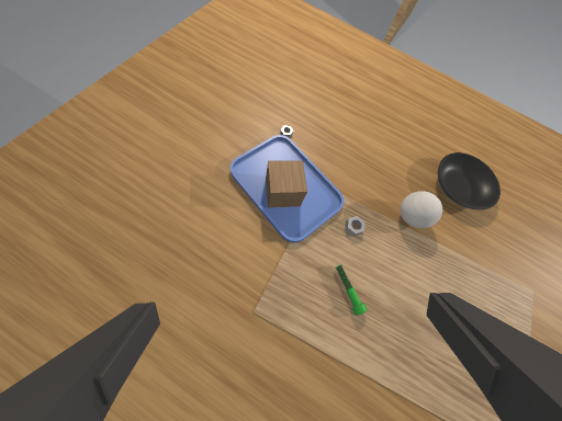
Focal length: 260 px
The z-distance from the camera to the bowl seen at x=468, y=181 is 461 millimetres.
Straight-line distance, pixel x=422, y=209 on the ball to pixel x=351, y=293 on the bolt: 156 millimetres.
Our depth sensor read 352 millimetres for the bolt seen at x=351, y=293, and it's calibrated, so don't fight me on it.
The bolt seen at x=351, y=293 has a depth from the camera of 352 millimetres.
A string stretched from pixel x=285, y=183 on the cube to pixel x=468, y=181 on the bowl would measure 350 millimetres.
